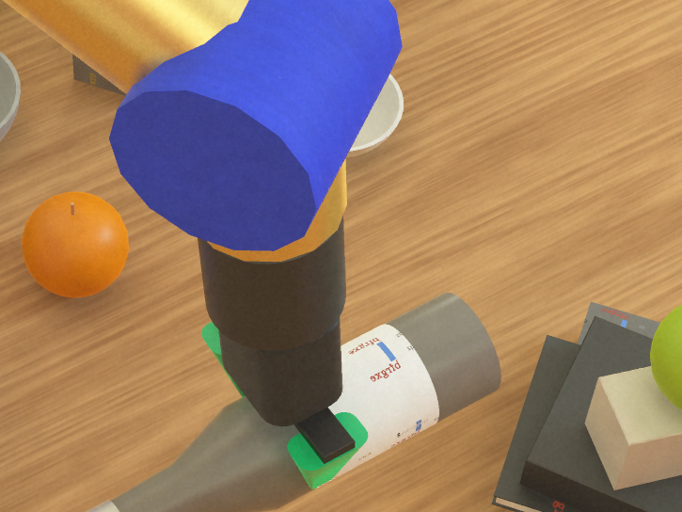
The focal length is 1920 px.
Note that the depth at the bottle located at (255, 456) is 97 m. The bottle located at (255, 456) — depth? That 97 m doesn't fit this picture. I'd estimate 97.1 cm.
